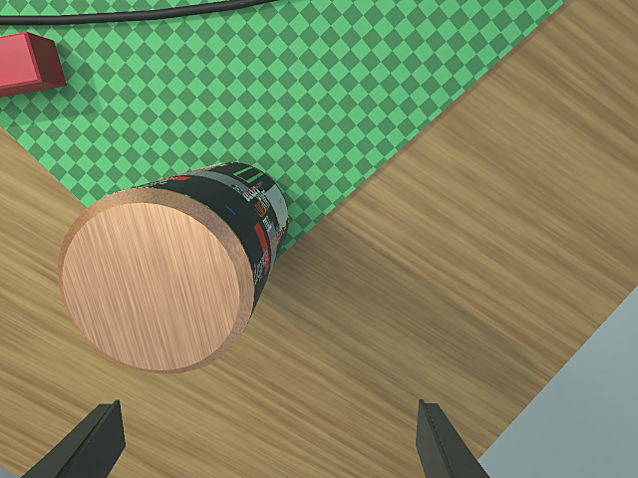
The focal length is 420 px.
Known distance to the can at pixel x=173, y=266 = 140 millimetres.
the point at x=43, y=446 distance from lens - 320 millimetres
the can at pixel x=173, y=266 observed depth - 140 millimetres
